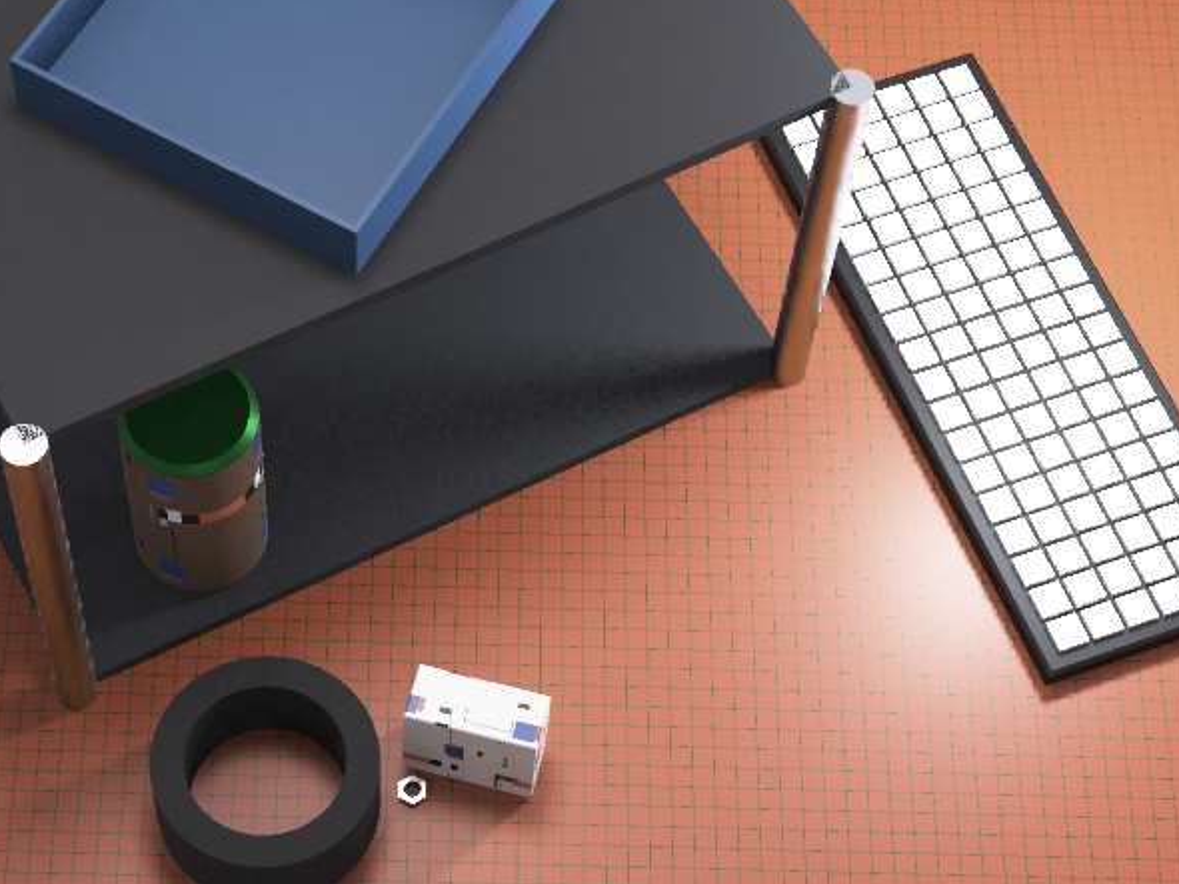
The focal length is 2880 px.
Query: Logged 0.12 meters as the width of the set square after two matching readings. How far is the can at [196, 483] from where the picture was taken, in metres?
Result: 1.32
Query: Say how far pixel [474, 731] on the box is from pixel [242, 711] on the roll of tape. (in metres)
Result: 0.12
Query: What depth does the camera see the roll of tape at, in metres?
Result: 1.38
